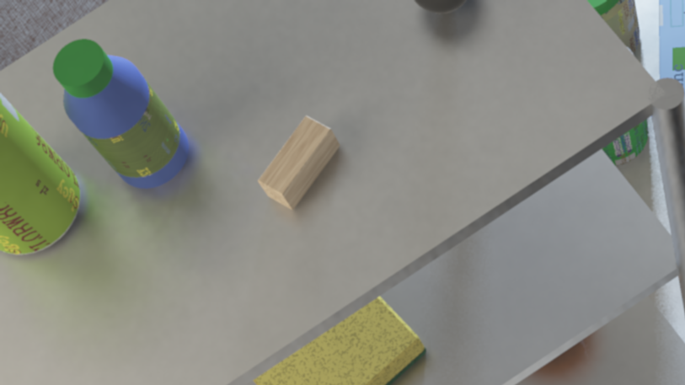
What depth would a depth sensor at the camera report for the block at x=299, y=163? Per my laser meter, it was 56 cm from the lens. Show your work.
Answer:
Distance from the camera = 56.0 cm (your figure)
Answer: 56.0 cm
